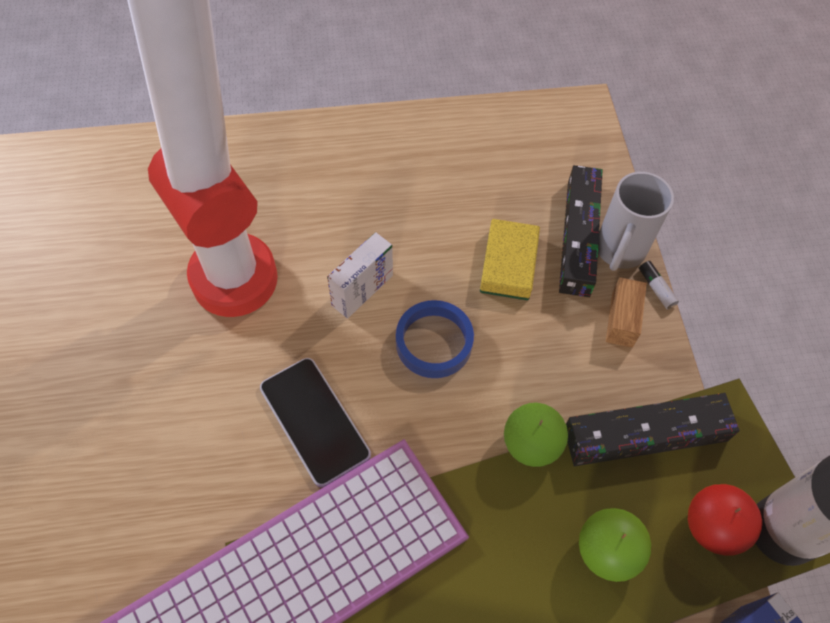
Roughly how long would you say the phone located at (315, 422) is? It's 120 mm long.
120 mm
